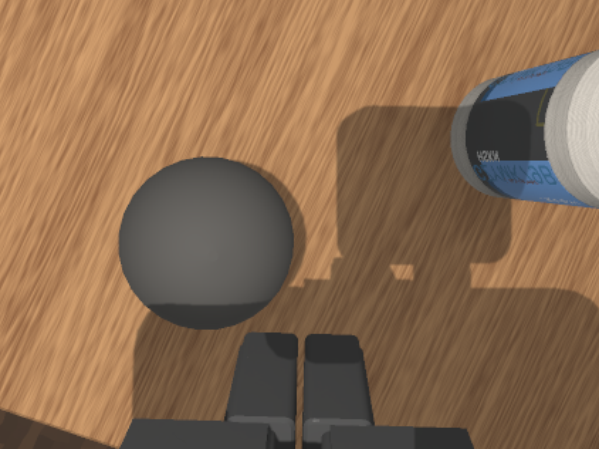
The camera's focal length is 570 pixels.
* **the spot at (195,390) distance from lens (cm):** 26.2
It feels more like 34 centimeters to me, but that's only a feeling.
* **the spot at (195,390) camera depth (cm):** 26.2
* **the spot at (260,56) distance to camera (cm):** 25.2
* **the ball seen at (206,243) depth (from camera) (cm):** 19
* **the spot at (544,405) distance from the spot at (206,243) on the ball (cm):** 21.3
